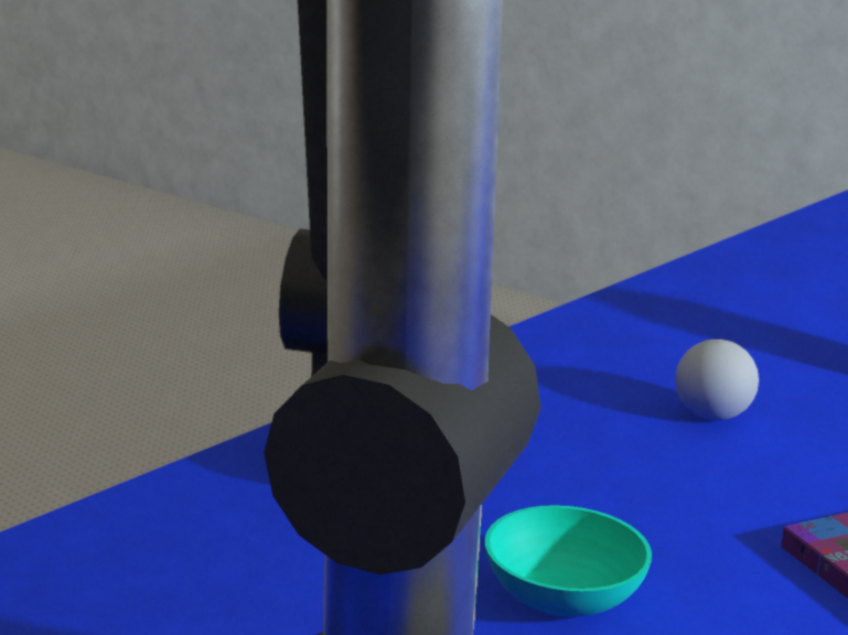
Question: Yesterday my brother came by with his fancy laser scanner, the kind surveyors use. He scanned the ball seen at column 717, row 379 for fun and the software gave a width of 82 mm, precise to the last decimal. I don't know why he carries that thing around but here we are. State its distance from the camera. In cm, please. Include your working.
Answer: Actual size = 8.2 cm, as given
Edge pixels: (675, 379), (758, 379)
Size in the image = 758 - 675 = 83 px
Focal length ~ 1600 px
Depth = focal length * actual size / size in the image = 1600 * 8.2 / 83 = 158.1 cm
